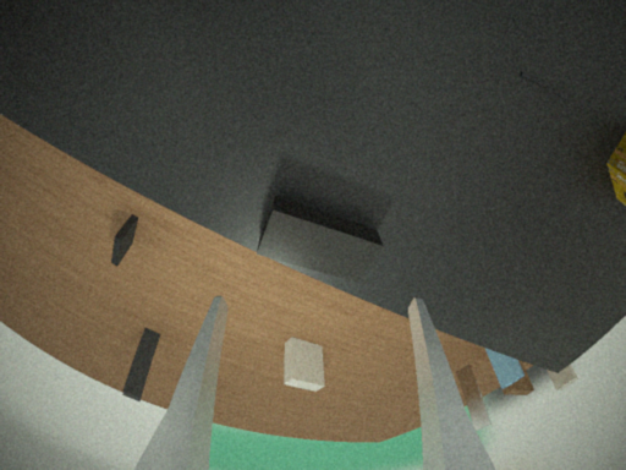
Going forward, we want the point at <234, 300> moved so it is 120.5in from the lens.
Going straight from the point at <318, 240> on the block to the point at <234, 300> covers 60.9in.
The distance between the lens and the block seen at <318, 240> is 8.8in.
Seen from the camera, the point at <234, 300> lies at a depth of 64.5in.
